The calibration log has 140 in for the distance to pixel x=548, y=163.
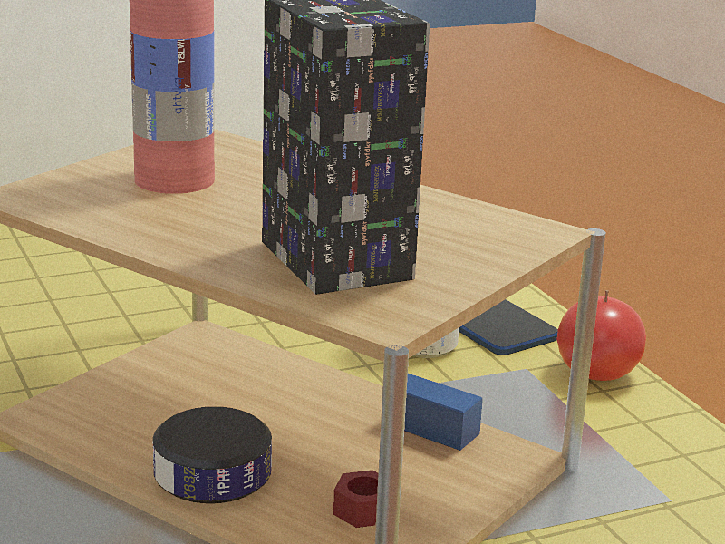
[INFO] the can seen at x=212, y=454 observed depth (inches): 30.3
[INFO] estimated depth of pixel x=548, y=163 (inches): 140
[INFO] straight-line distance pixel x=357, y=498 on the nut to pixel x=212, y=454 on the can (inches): 3.4
